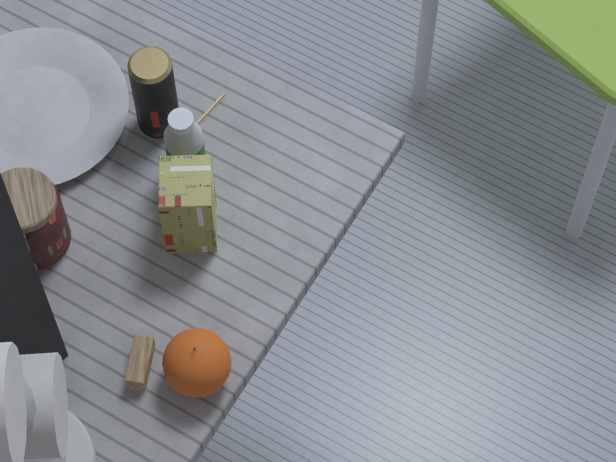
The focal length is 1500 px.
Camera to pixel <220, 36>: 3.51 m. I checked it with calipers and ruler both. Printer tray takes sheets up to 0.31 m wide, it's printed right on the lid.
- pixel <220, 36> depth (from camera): 3.51 m
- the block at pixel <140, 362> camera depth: 2.15 m
